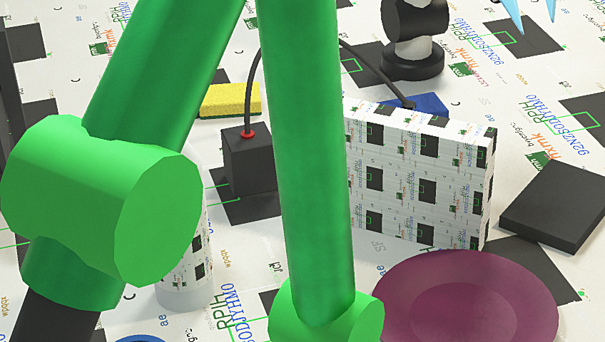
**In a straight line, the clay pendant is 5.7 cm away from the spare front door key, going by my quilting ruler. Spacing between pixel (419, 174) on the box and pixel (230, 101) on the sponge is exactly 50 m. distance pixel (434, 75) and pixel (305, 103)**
about 107.2 cm

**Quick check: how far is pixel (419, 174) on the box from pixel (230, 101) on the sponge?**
I think there's been a mix-up: it looks like 50.1 cm, not 50 m.

